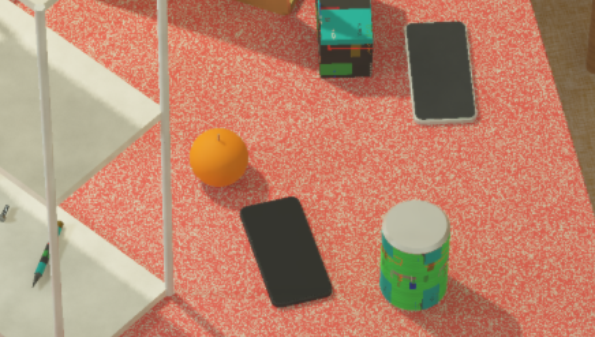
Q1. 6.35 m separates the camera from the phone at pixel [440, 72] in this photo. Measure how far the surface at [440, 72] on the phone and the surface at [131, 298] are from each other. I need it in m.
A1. 0.66 m

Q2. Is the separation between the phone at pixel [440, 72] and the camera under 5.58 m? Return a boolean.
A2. false

